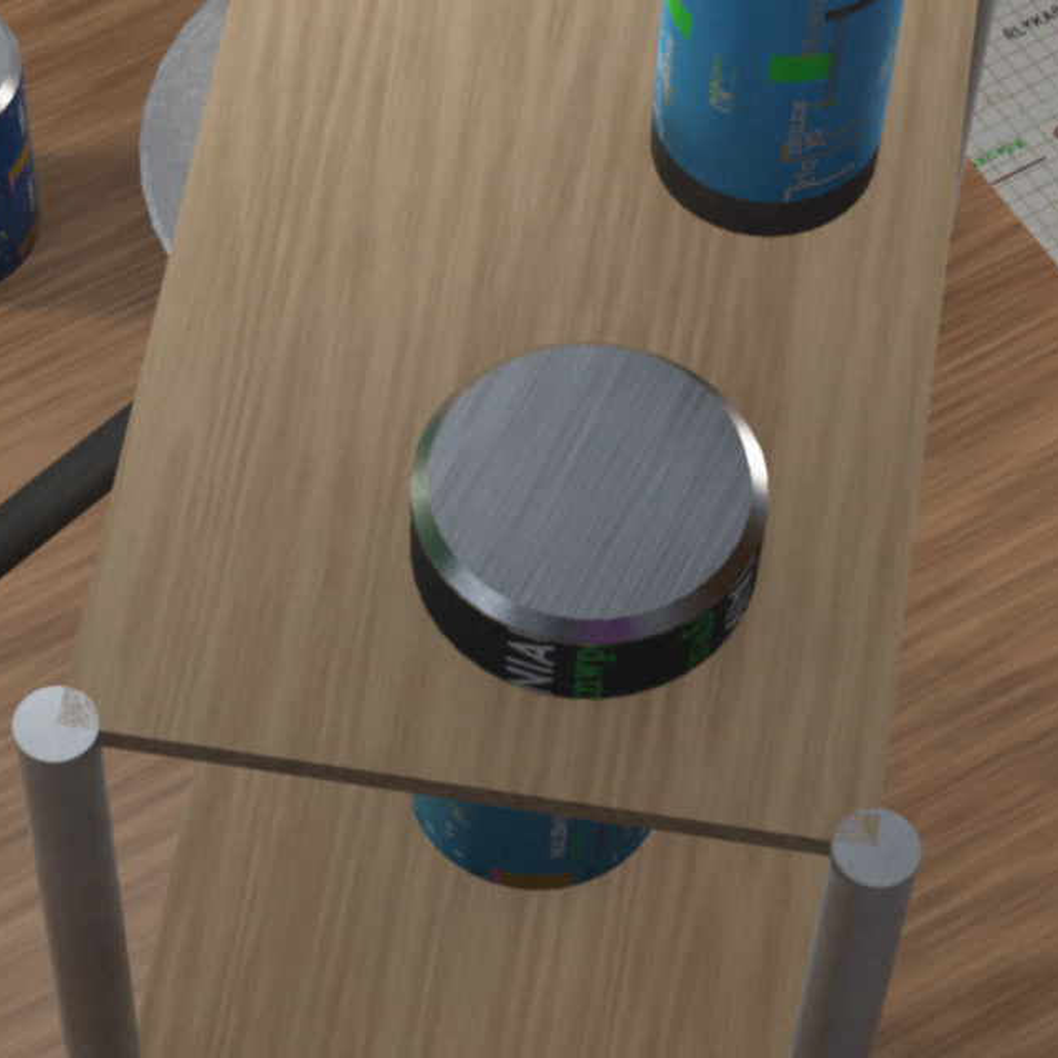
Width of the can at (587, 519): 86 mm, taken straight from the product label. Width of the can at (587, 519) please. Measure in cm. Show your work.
True size ≈ 8.6 cm (your figure)
No estimate is needed, so the answer is 8.6 cm.
